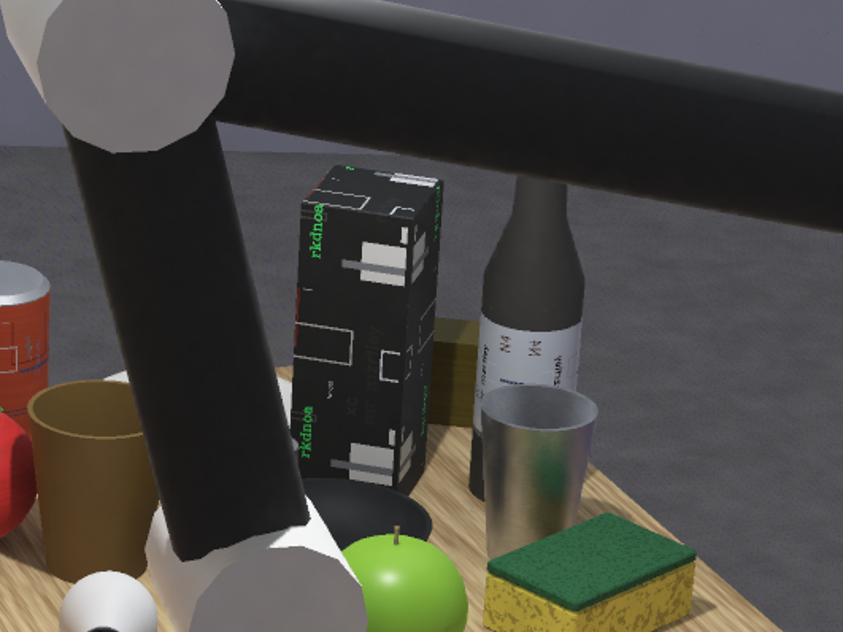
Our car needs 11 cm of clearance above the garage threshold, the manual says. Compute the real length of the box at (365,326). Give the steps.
Depth ≈ 211.8 cm
Edge pixels: (353, 478), (374, 171)
Apparent span = √((374 − 353)² + (478 − 171)²) = 308 px
Focal length ≈ 3600 px
True span = depth × apparent span / focal length = 211.8 × 308 / 3600 = 18.1 cm
